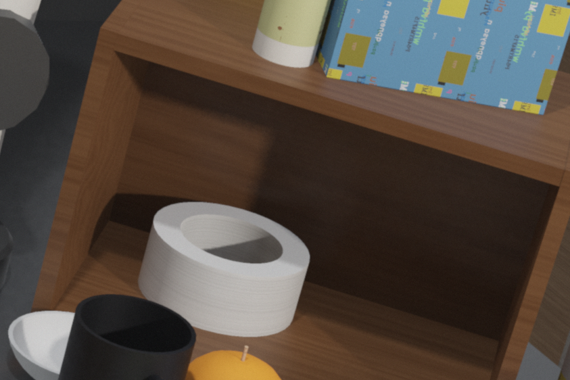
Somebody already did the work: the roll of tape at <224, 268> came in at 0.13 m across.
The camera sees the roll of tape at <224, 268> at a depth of 2.17 m.
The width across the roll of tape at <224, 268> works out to 0.13 m.
